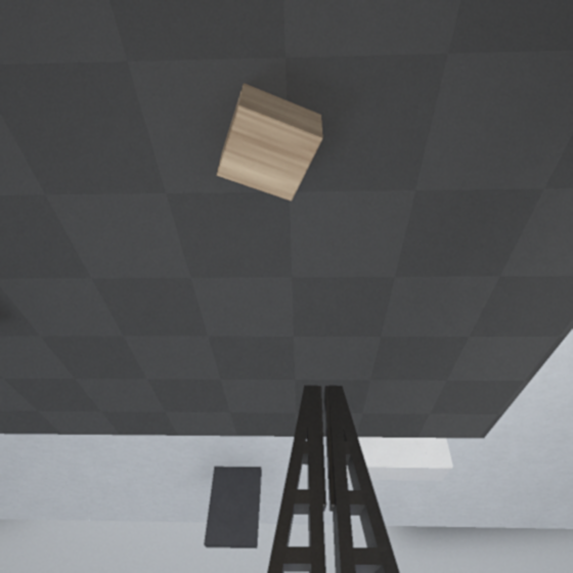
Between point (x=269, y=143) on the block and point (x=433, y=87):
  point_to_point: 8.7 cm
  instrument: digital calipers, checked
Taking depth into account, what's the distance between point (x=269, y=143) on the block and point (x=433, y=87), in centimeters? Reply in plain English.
You said it's 8.7 cm.

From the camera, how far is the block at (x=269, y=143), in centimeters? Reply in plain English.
20.6 cm from the camera.

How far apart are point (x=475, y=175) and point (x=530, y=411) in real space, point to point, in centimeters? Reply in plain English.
Straight line: 335 cm.

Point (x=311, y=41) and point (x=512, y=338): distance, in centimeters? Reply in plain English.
I get 30 cm.

